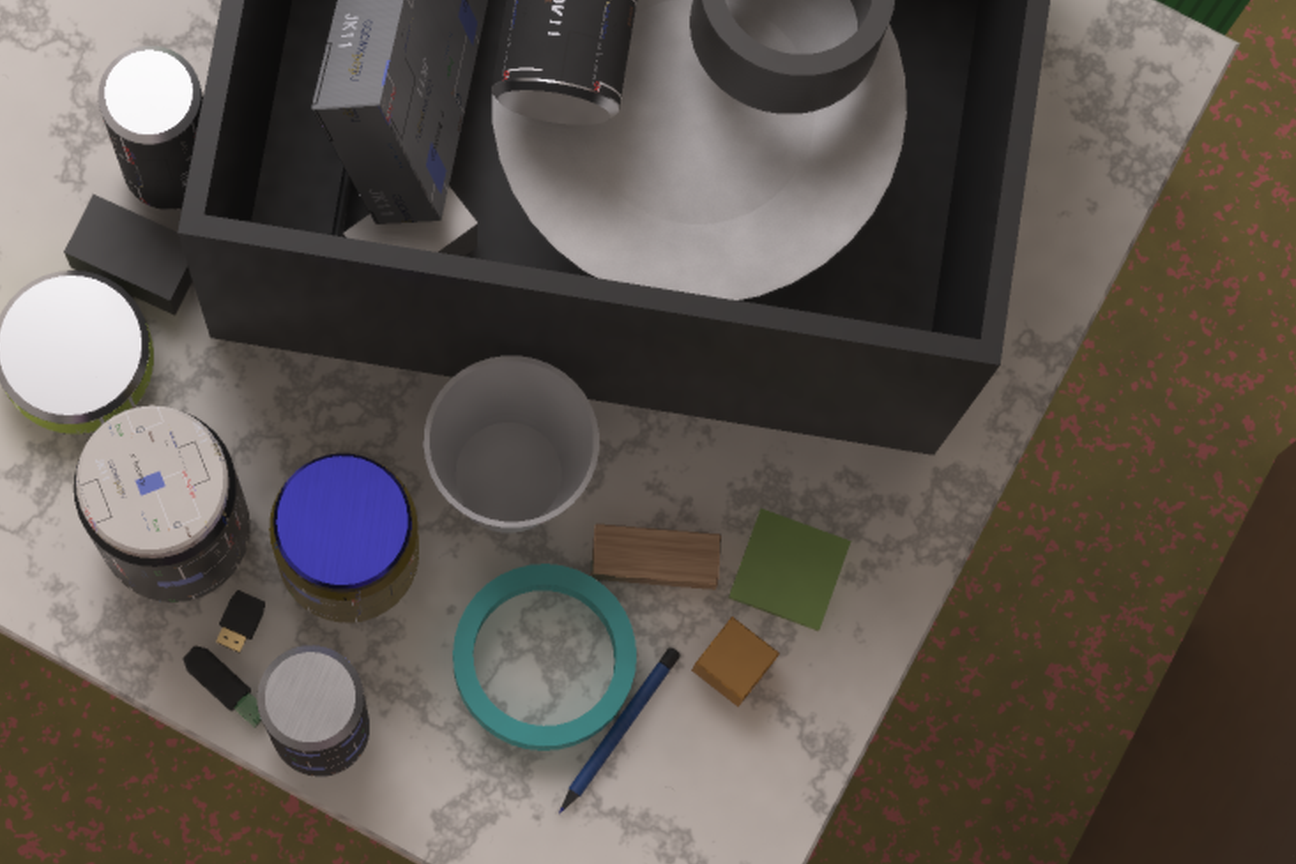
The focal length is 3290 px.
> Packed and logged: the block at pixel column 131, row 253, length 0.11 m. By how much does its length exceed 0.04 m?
0.07 m
